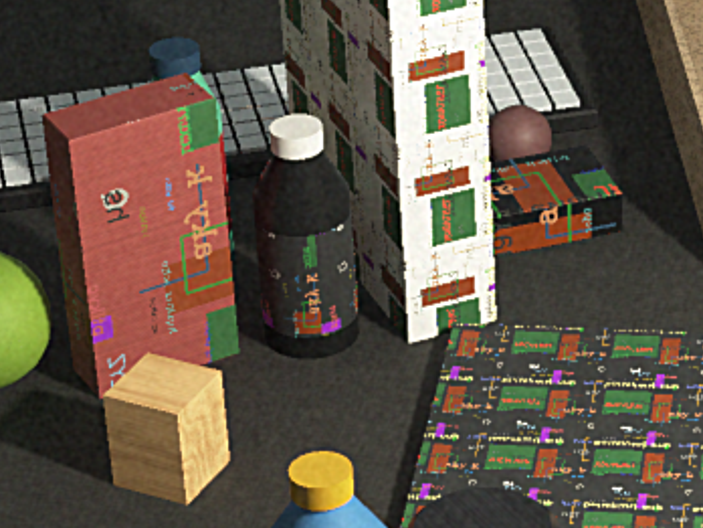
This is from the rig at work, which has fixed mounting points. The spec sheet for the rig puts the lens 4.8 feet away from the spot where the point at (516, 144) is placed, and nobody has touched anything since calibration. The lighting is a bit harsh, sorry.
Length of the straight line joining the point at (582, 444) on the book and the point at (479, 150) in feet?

0.5

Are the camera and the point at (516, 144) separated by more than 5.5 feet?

no

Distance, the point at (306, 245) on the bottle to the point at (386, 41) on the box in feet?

0.3

